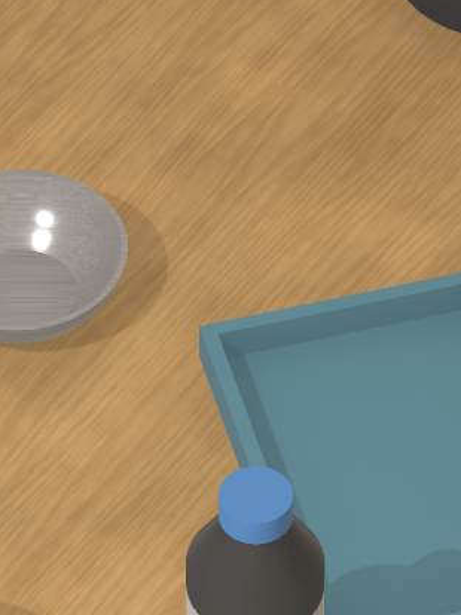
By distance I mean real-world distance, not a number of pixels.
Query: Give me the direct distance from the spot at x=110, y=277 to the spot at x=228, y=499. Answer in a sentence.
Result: From the spot at x=110, y=277 to the spot at x=228, y=499 it is 0.27 metres.
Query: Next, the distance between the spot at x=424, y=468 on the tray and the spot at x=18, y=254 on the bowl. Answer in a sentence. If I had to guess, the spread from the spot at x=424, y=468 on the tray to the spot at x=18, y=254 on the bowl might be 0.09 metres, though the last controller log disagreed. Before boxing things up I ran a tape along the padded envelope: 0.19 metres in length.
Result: The distance from the spot at x=424, y=468 on the tray to the spot at x=18, y=254 on the bowl is 0.22 metres.
